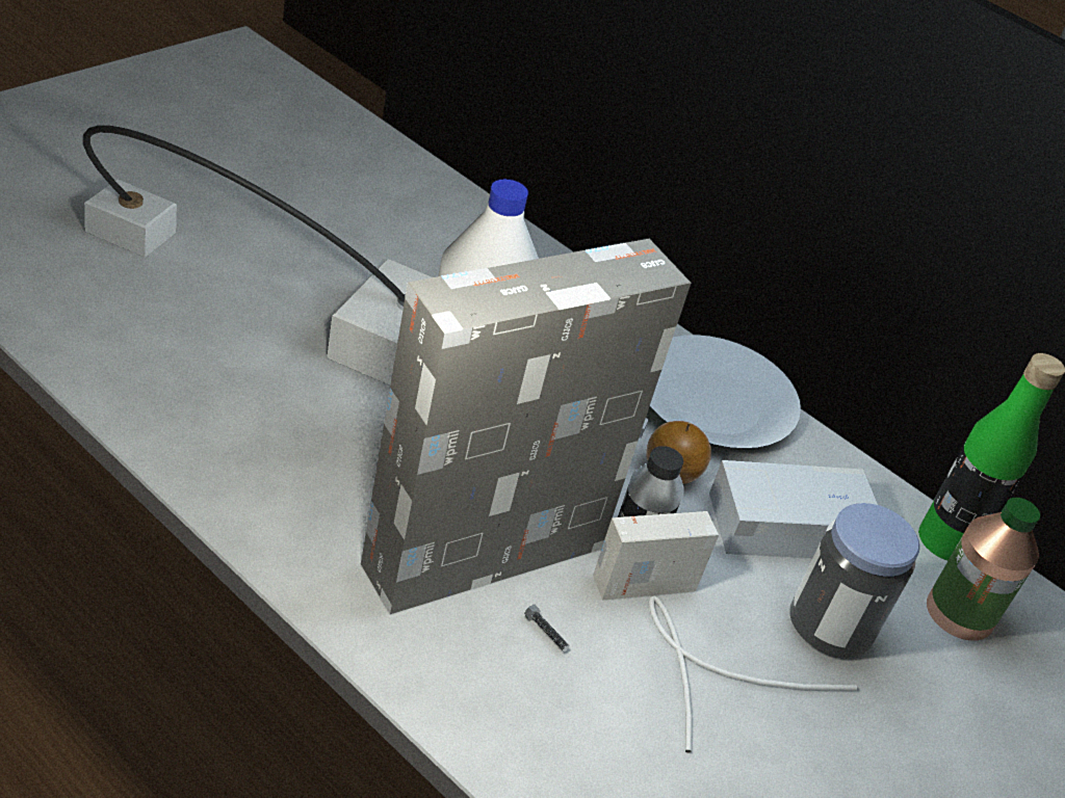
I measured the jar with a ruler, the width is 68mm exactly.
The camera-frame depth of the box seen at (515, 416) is 936mm.
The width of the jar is 68mm.
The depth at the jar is 1016mm.
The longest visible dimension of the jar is 121mm.
